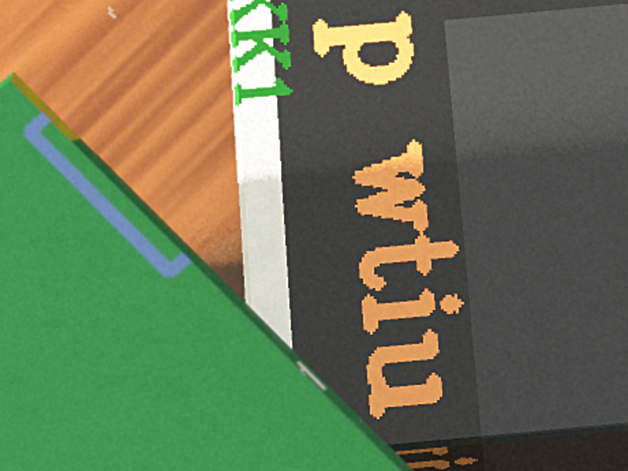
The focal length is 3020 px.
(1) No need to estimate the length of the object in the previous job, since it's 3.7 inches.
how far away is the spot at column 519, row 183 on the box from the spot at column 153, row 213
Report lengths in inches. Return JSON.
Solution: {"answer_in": 7.8}
